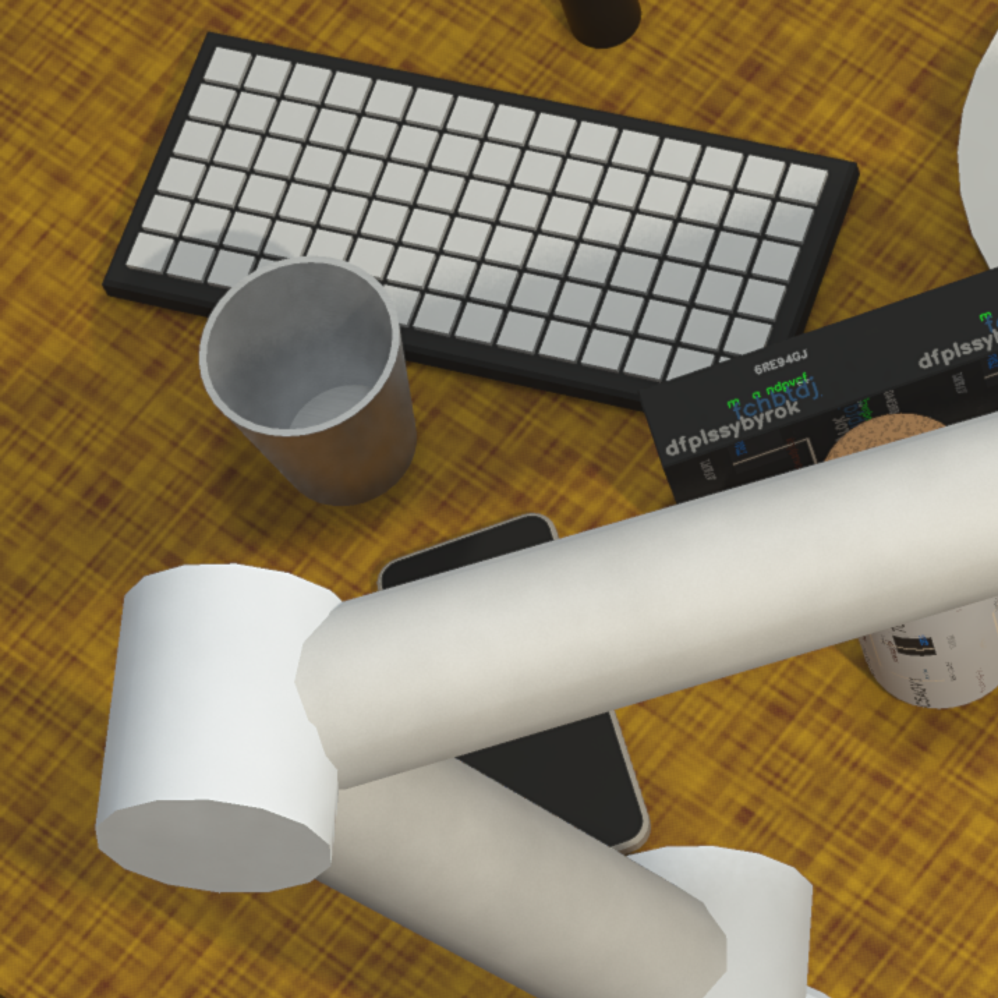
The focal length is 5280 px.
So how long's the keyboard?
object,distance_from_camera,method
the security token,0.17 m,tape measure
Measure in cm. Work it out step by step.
Distance from the camera: about 223.8 cm
Opposite edges: (151, 166), (814, 300)
Size in pixels = sqrt((814 - 151)^2 + (300 - 166)^2) = 676 px
Real size = distance from the camera * size in pixels / focal length = 223.8 * 676 / 5280 = 28.7 cm
